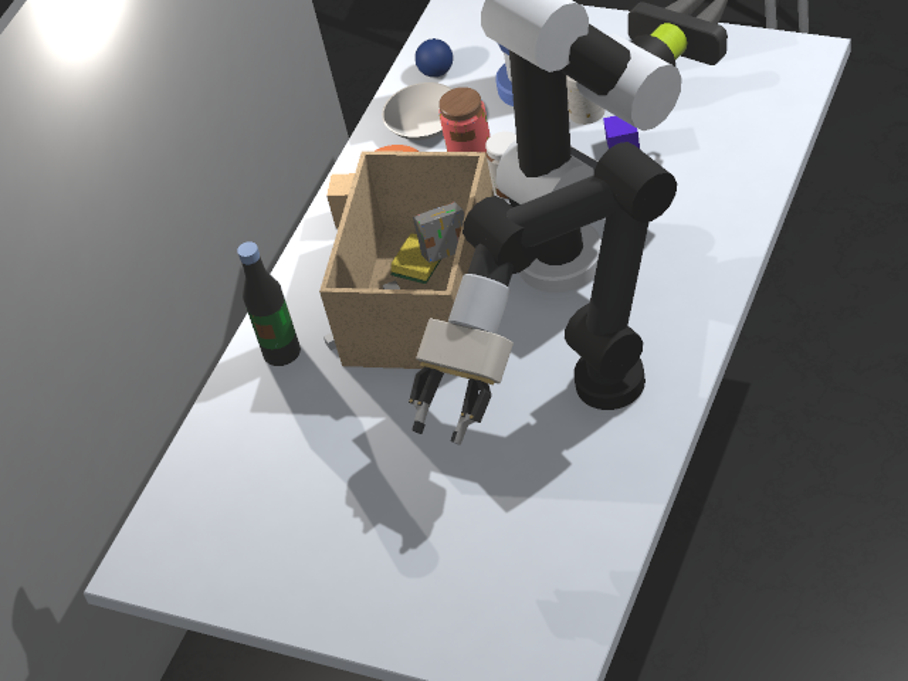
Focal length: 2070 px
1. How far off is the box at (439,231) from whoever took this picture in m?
That's 3.21 metres.
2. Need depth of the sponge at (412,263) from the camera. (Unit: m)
Depth: 3.23 metres.
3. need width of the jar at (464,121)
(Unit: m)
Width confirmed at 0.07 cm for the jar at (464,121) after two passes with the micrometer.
About 0.07 metres, going by the photo. Is 0.07 cm a typo?
